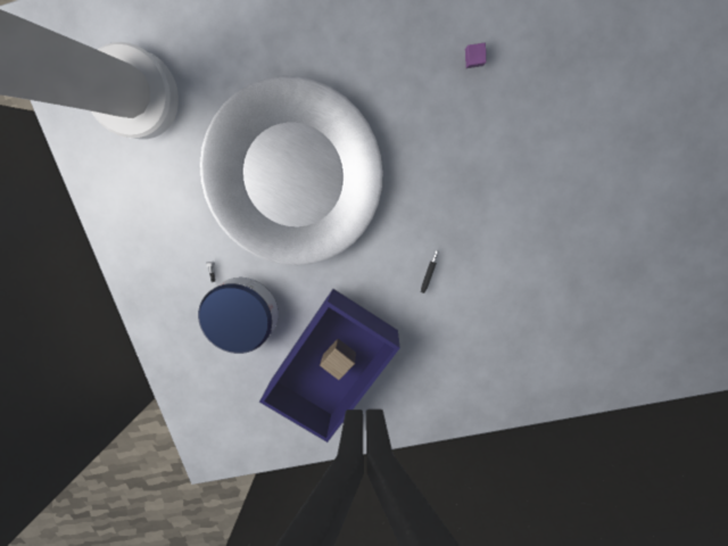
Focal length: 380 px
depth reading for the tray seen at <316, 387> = 479 mm
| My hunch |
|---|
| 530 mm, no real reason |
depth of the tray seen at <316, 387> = 479 mm
